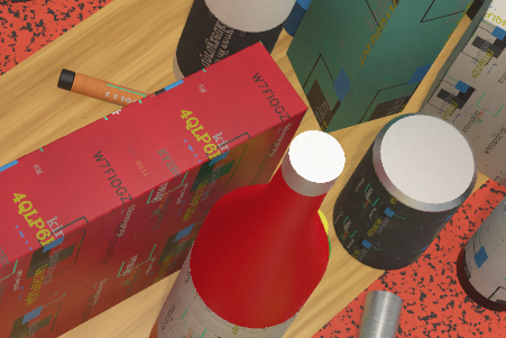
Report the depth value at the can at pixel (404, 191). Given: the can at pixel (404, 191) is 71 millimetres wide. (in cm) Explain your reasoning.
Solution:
Physical size ≈ 7.1 cm, as given
Endpoints: (362, 159), (445, 225)
Size in pixels = √((445 − 362)² + (225 − 159)²) = 106 px
Focal length ≈ 1610 px
Distance from the camera = focal length × physical size ÷ size in pixels = 1610 × 7.1 ÷ 106 = 107.8 cm
